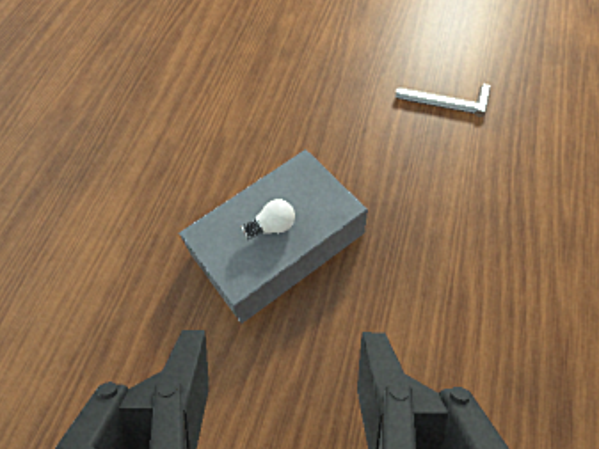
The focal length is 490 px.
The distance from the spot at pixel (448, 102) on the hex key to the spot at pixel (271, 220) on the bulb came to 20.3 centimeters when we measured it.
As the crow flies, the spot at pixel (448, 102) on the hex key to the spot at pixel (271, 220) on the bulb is 20.3 centimeters.
